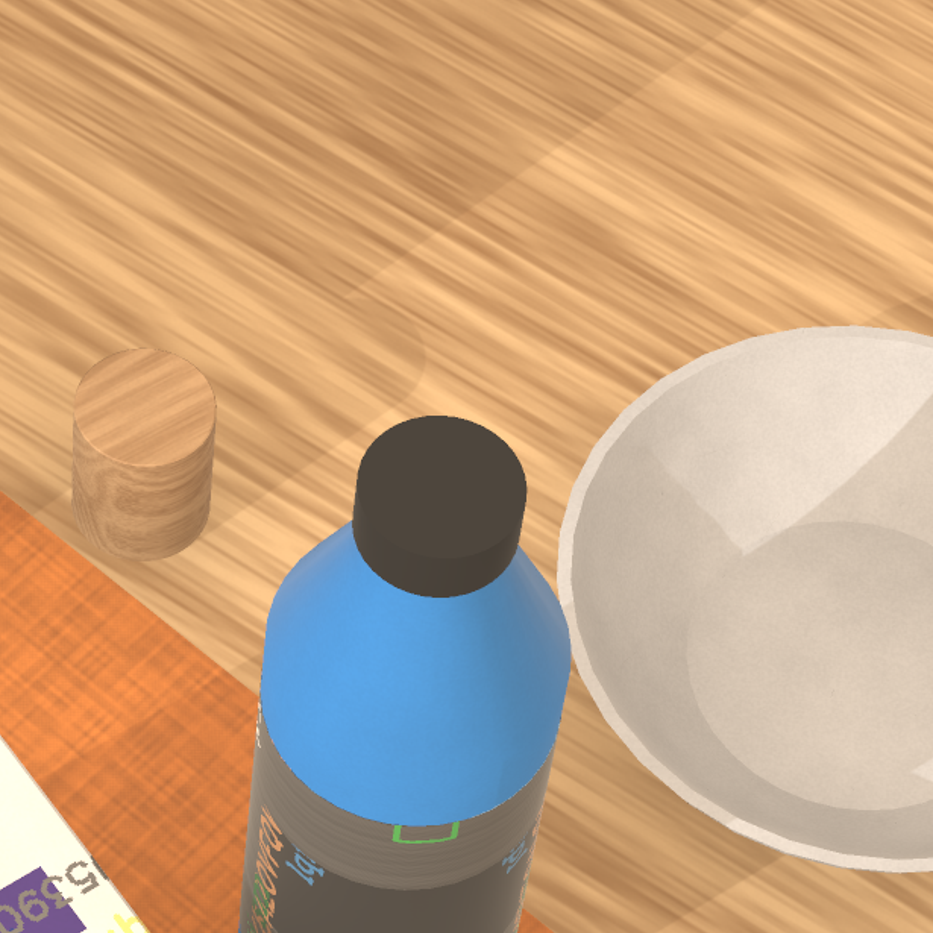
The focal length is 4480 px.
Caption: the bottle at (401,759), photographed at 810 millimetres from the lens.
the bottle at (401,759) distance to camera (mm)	810
